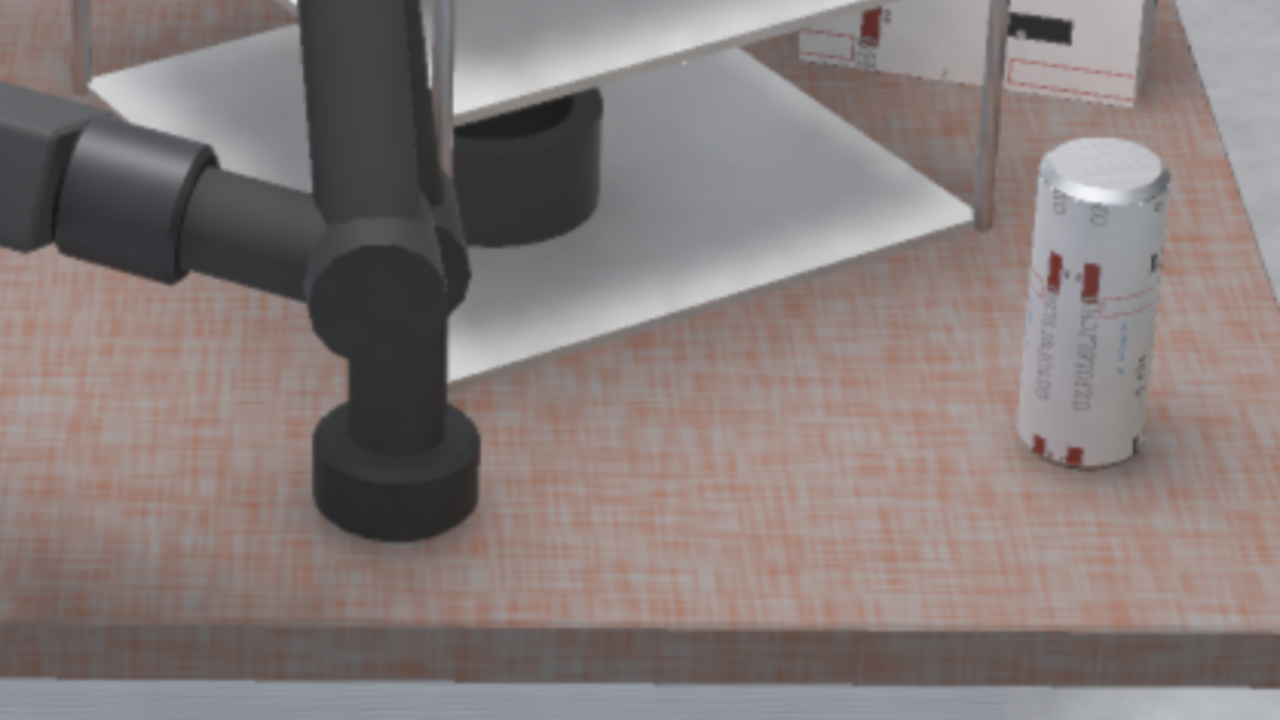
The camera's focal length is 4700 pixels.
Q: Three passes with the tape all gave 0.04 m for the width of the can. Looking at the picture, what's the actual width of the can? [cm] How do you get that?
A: Actual span = 4.0 cm (from the question)
No estimate is needed, so the answer is 4.0 cm.
